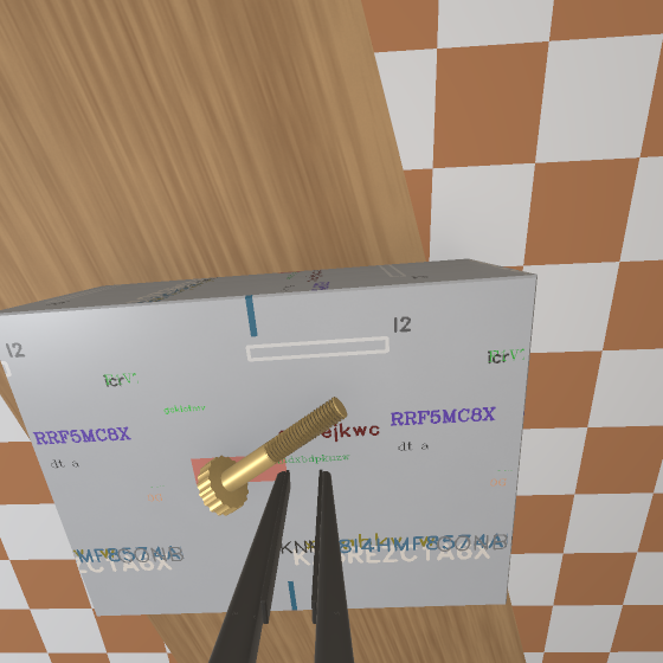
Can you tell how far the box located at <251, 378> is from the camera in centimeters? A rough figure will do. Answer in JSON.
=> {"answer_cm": 12}
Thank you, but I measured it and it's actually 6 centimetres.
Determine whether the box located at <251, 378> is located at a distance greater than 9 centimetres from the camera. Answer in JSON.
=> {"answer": false}
